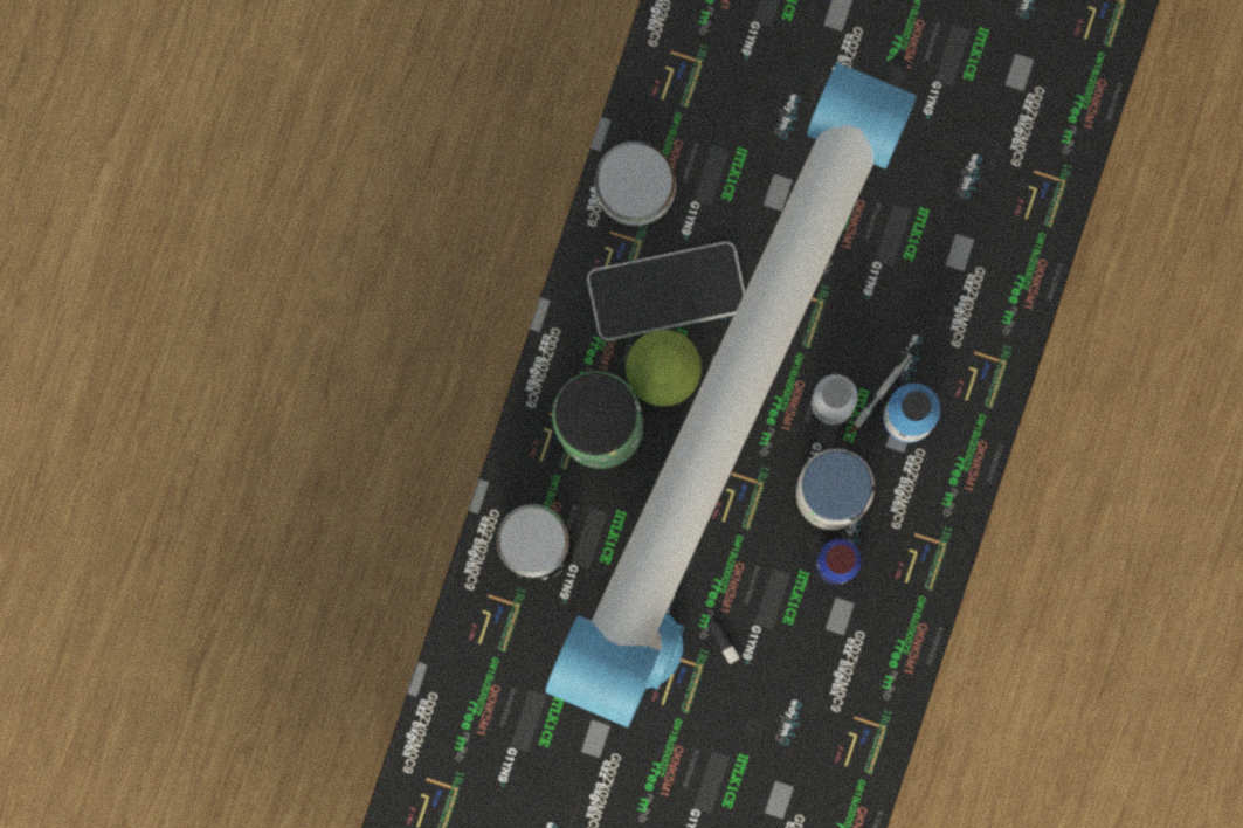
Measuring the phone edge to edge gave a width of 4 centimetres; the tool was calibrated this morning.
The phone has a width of 4 centimetres.
